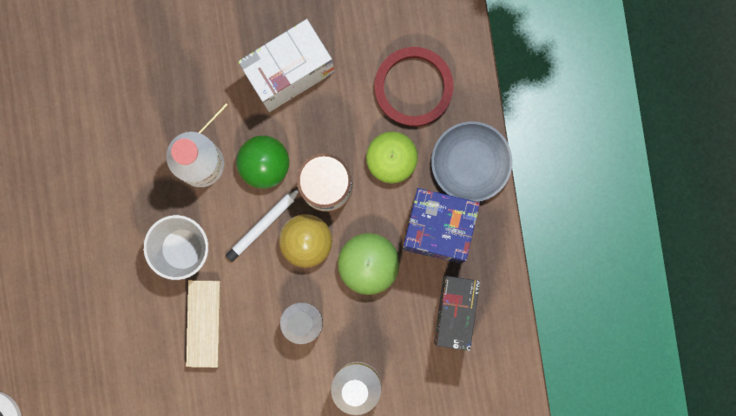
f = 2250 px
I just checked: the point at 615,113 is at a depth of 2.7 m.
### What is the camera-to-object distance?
2.7 m.

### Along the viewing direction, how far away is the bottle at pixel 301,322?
2 m.

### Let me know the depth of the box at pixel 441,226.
2 m.

